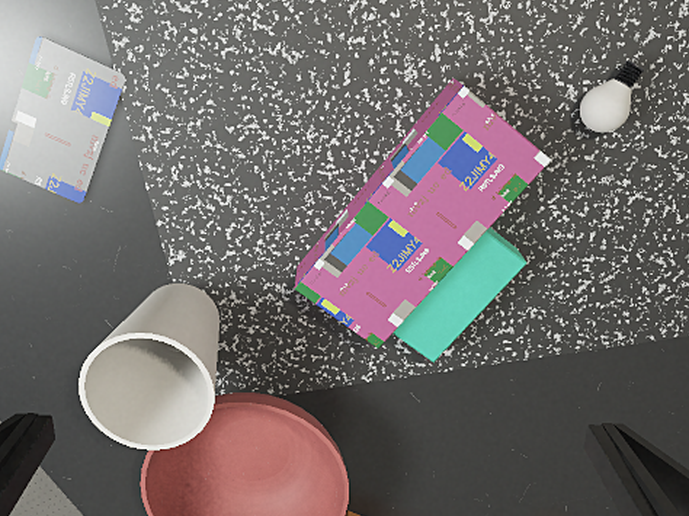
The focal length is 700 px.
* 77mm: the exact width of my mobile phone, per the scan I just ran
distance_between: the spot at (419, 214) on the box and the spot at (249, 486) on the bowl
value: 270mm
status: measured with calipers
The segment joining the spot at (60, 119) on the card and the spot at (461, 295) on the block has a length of 289mm.
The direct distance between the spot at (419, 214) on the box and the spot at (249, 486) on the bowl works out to 270mm.
